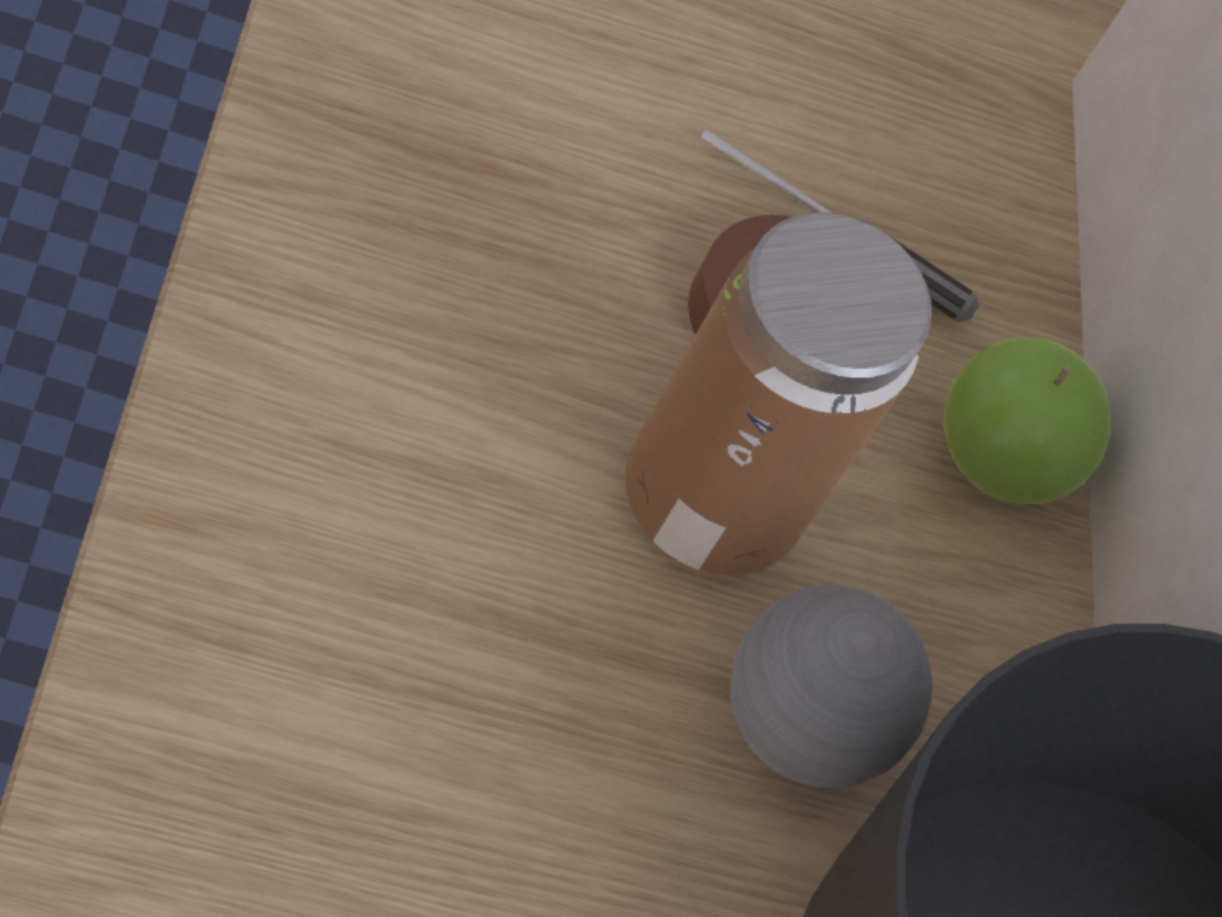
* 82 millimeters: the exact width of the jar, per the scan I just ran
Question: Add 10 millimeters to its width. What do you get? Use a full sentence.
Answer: That would be 92 millimeters.

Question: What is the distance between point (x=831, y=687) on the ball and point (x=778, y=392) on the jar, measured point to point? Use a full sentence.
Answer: Between point (x=831, y=687) on the ball and point (x=778, y=392) on the jar, the distance is 125 millimeters.

